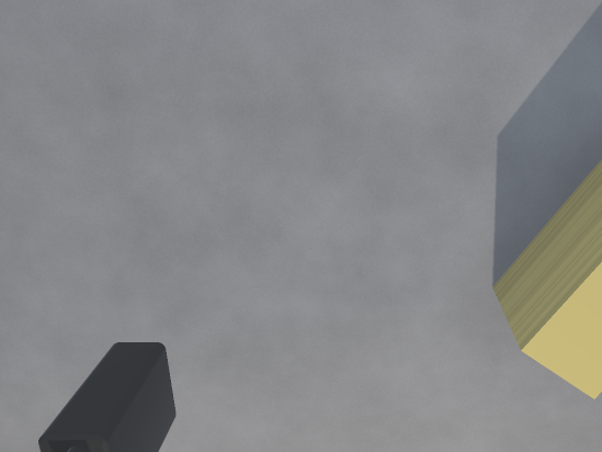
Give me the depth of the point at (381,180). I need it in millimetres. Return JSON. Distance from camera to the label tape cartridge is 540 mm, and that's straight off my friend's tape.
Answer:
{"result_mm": 271}
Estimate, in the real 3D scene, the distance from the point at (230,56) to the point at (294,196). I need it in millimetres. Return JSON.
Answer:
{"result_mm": 68}
